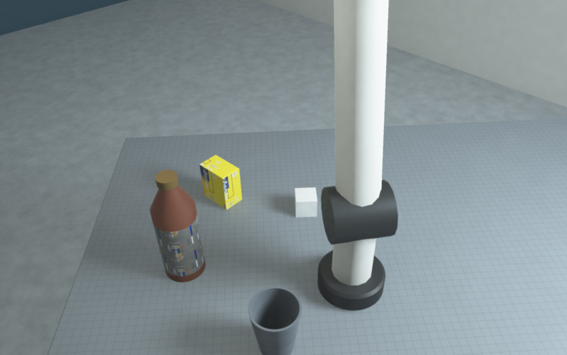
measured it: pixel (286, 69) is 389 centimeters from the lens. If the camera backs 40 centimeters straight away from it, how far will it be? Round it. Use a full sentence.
Going by the figure you gave, it's 429 centimeters.

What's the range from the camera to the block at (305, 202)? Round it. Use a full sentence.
Measured from the camera, the block at (305, 202) is 115 centimeters away.

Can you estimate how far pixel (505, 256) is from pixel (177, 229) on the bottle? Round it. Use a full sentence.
Measured point to point, pixel (177, 229) on the bottle and pixel (505, 256) are 71 centimeters apart.

